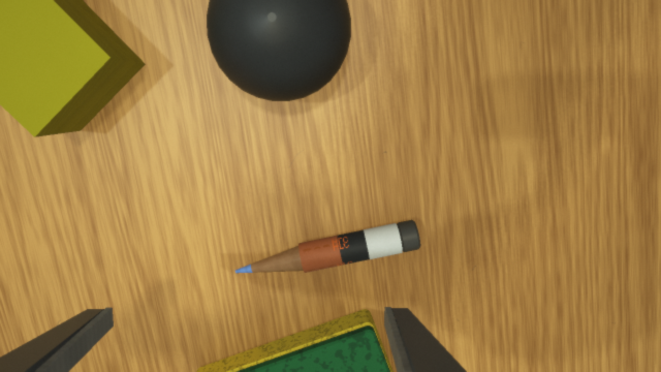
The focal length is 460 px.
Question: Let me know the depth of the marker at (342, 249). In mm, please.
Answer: Roughly 217mm.

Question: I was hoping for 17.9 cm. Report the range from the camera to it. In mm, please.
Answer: Roughly 217mm.

